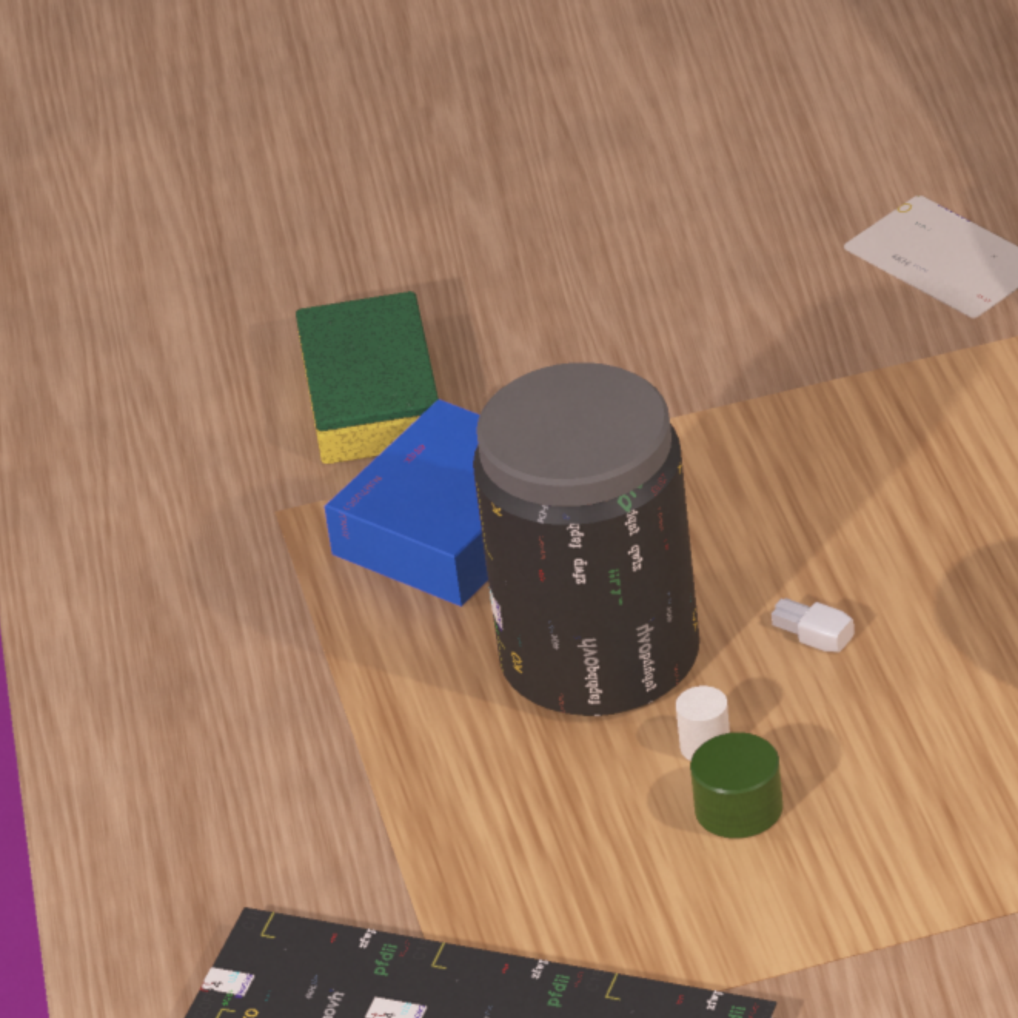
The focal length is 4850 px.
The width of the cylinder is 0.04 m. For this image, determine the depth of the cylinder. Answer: around 2.25 m
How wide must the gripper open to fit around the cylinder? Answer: 0.04 m
